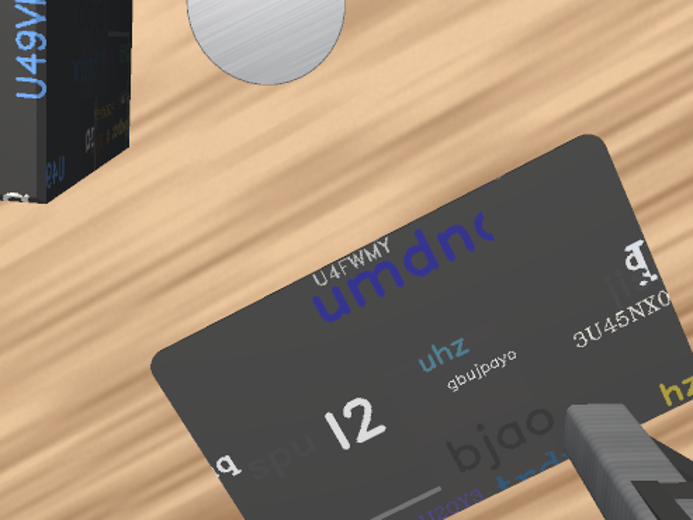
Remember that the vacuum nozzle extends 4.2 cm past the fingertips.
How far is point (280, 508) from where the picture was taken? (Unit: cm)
14.5 cm
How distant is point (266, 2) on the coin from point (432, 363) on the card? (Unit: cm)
6.7 cm
